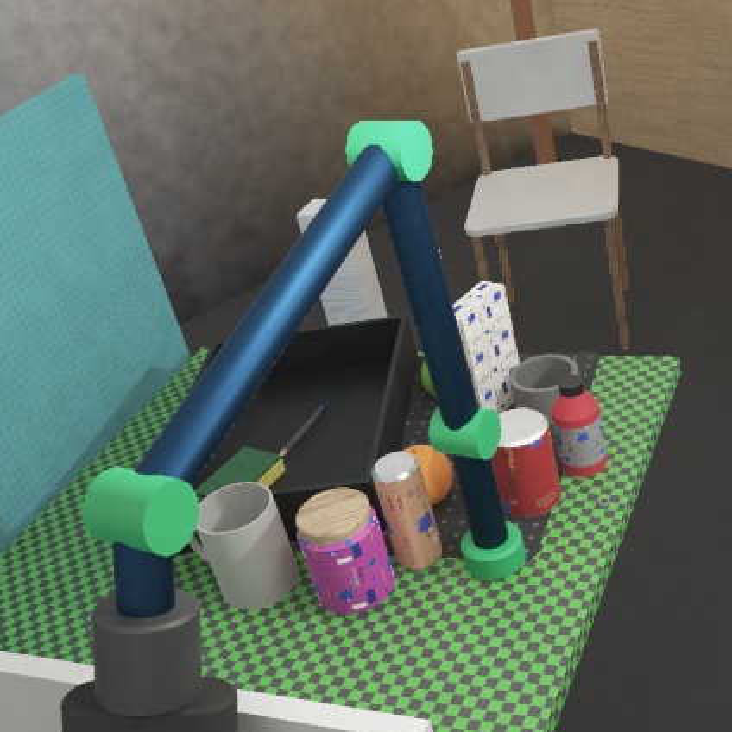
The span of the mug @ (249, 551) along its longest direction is 0.5 feet.
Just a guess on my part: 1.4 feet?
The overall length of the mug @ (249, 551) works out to 0.5 feet.
